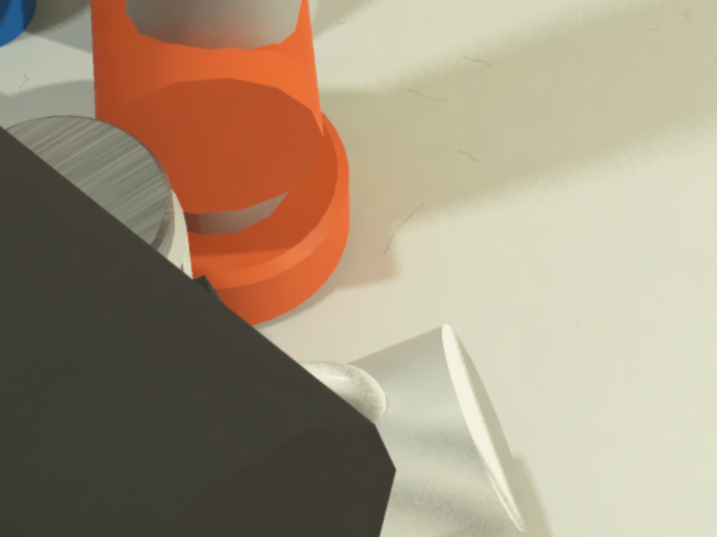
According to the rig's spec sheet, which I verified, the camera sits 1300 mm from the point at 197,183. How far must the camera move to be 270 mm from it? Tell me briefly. Going by the figure you gave, it's 1030 mm.
